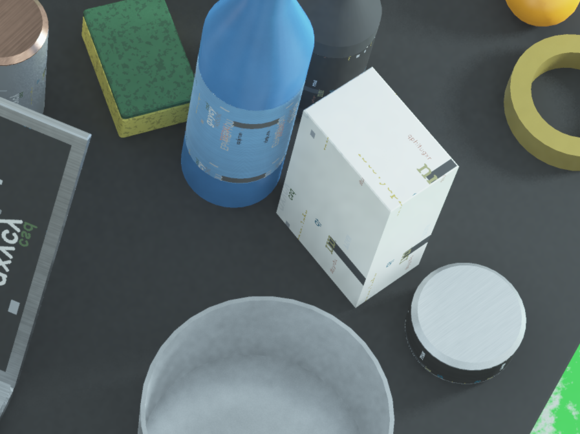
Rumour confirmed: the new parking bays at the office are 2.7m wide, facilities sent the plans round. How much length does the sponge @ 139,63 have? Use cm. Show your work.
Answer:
Depth: about 165.7 cm
Edge pixels: (118, 2), (164, 127)
Span in the image = sqrt((164 - 118)^2 + (127 - 2)^2) = 133 px
Focal length: about 2210 px
Real span = depth * span in the image / focal length = 165.7 * 133 / 2210 = 10.0 cm
